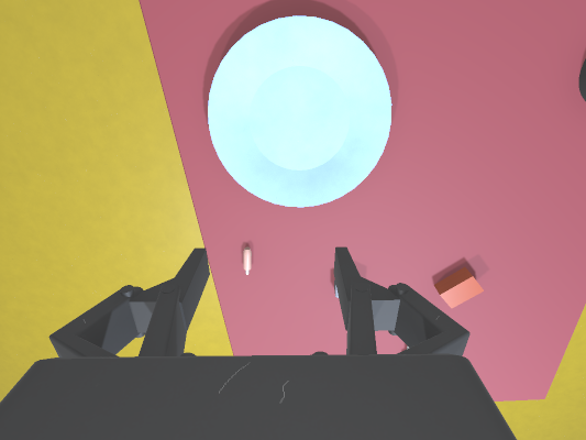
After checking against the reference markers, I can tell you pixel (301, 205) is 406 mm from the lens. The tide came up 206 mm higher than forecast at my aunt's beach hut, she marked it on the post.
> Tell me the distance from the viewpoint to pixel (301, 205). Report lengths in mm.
406 mm
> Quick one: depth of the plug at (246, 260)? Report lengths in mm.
457 mm
